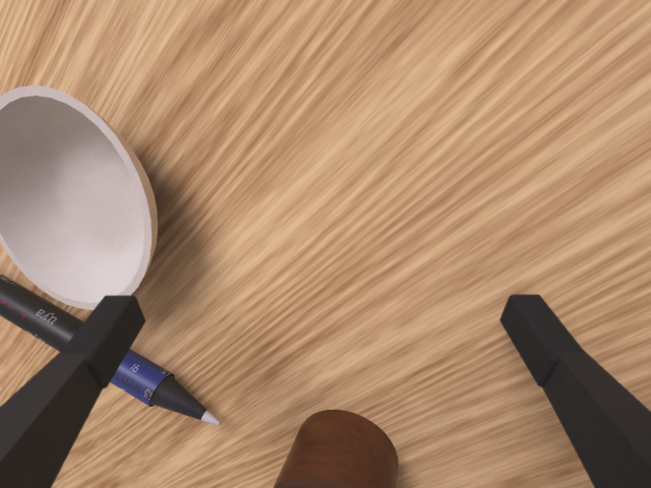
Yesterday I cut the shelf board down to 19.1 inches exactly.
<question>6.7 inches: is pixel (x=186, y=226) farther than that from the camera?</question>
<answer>no</answer>
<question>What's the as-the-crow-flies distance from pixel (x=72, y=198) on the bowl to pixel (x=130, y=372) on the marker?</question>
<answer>Somewhere around 3 inches.</answer>
